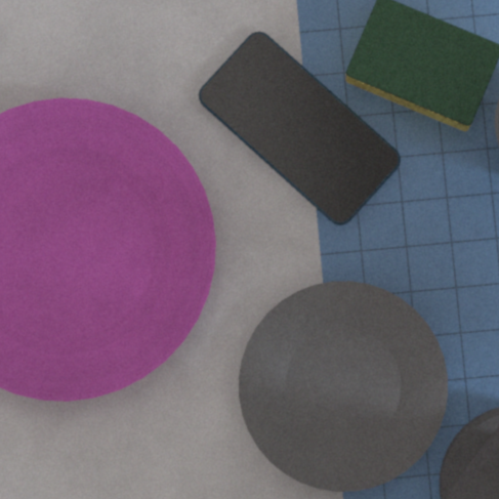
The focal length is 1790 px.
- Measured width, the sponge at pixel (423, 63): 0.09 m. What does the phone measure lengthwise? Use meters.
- Roughly 0.19 m.
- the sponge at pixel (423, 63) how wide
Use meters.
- 0.09 m.
